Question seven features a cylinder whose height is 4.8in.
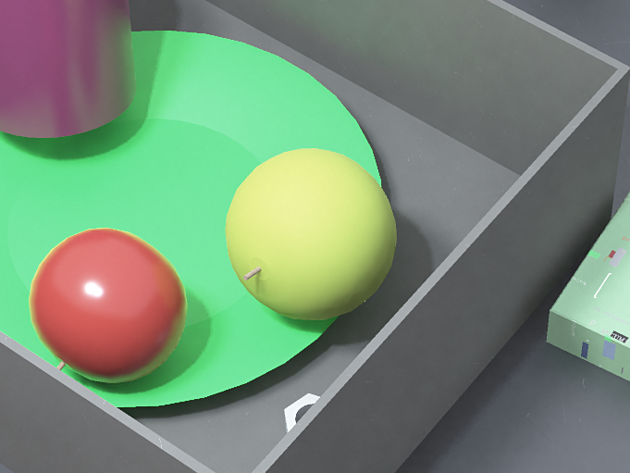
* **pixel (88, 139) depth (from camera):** 46in.
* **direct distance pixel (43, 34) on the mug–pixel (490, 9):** 8.8in.
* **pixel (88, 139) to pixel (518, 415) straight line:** 11.1in.
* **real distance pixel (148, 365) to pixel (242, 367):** 2.1in.
